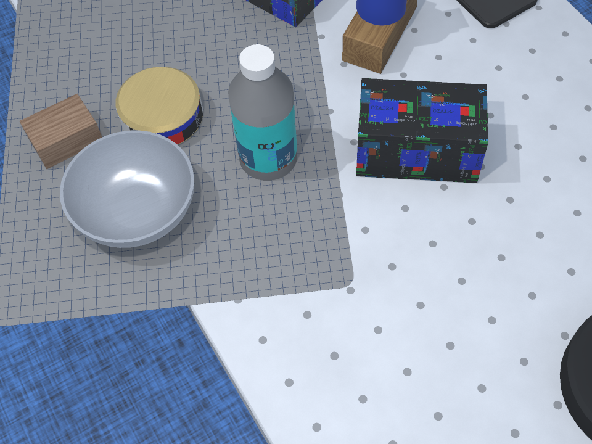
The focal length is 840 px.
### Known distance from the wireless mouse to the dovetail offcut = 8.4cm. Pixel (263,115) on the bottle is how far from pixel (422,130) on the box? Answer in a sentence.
It comes to 14.9cm.

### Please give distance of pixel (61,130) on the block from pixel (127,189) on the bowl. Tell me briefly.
roughly 8.8cm

